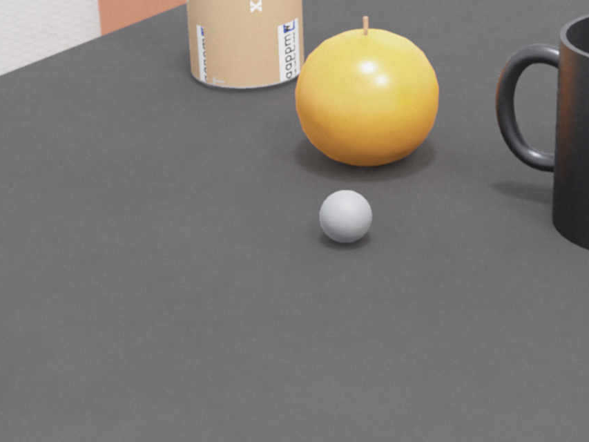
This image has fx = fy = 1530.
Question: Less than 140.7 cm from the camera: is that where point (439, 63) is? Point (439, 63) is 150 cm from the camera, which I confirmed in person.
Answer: Nope

